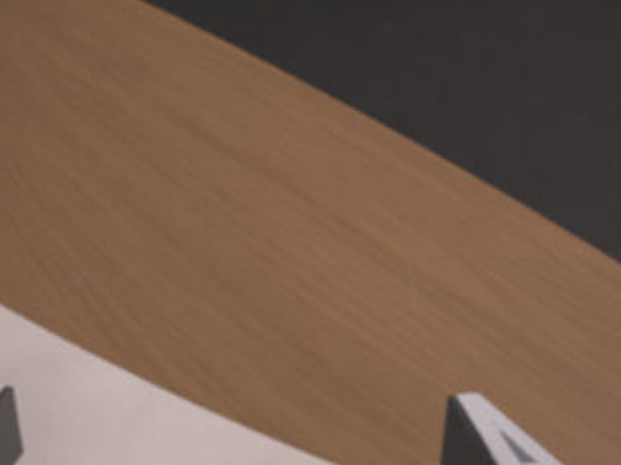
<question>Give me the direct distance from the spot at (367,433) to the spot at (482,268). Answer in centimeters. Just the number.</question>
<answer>7.3</answer>
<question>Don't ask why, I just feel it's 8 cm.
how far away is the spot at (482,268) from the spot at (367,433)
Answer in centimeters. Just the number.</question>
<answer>7.3</answer>
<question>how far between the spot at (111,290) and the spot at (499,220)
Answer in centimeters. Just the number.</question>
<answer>15.1</answer>
